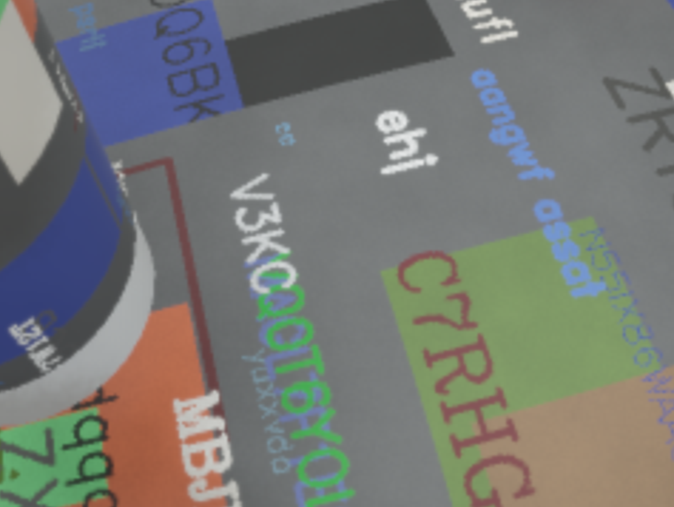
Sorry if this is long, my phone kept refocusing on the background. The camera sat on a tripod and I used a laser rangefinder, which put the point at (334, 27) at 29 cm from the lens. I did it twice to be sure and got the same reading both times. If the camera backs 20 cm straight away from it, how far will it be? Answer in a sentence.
That comes to 49 cm.
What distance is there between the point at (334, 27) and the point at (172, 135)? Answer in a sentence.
I get 6.4 cm.
